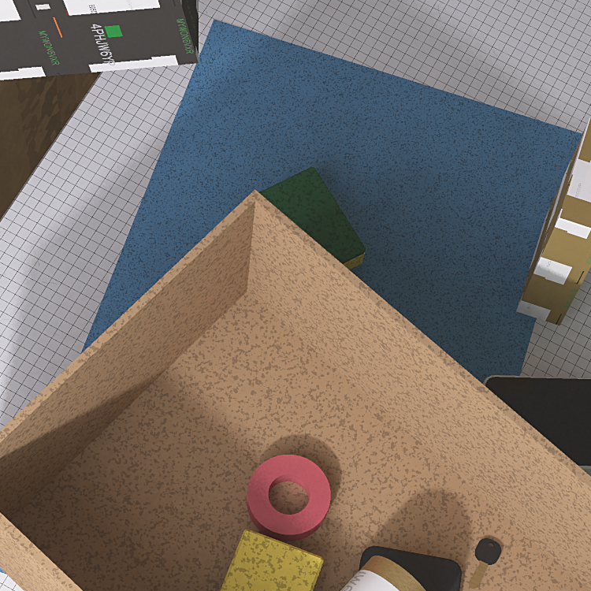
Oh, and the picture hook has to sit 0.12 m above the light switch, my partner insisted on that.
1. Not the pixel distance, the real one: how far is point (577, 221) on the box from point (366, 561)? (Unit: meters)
approx 0.3 m
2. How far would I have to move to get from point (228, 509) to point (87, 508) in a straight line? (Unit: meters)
roughly 0.11 m
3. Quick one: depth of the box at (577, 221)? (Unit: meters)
1.3 m.
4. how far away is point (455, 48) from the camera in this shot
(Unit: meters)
It's 1.56 m away.
